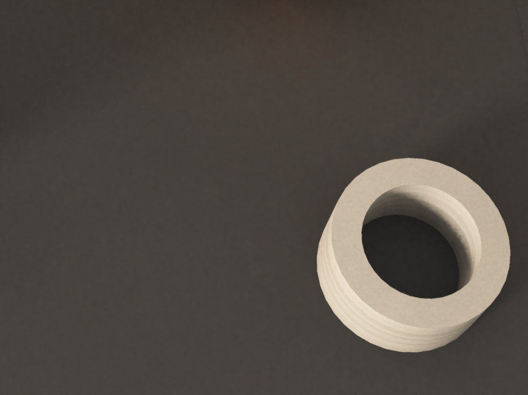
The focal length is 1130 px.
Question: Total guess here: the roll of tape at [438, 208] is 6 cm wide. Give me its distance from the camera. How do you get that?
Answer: Real size ≈ 4.6 cm
Endpoints: (333, 210), (491, 302)
Size in pixels = sqrt((491 - 333)^2 + (302 - 210)^2) = 183 px
Distance = focal length * real size / size in pixels = 1130 * 4.6 / 183 = 28.4 cm
